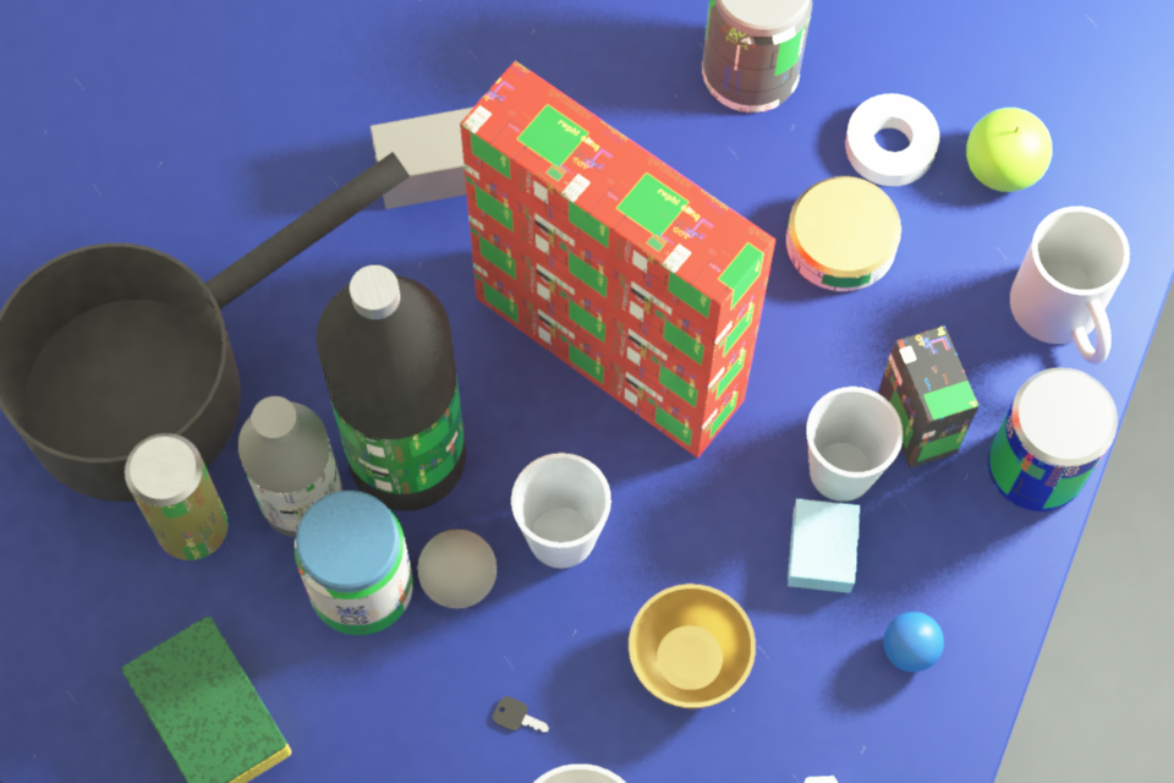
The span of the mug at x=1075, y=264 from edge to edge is 0.07 m.
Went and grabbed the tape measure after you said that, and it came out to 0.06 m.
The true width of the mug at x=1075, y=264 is 0.06 m.
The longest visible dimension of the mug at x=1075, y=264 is 0.1 m.
